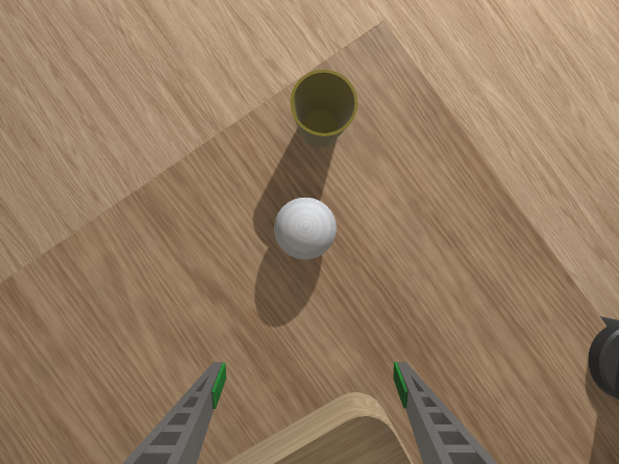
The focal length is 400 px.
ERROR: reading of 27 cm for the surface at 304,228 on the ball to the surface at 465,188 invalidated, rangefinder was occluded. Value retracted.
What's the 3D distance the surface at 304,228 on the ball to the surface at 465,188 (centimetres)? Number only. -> 20.8
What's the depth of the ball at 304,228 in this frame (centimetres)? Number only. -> 39.4
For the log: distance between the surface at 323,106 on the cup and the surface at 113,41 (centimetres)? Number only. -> 94.9
